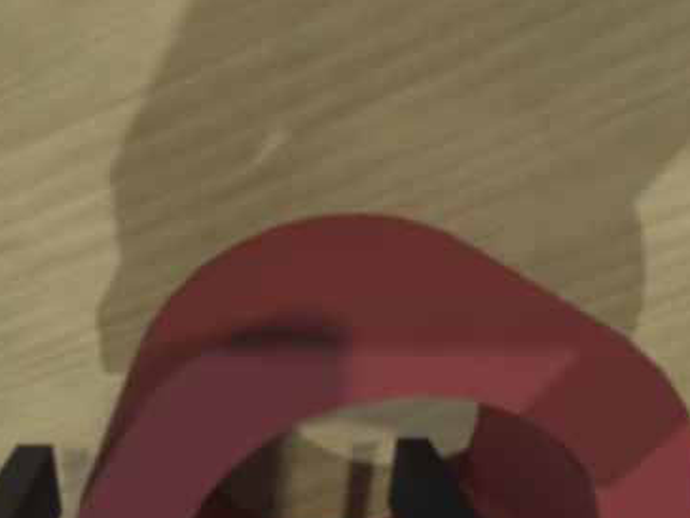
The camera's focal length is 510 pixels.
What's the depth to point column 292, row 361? 2.8 in
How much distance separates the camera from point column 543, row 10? 4.5 in
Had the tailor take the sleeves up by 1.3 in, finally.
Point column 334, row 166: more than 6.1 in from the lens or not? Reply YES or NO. NO
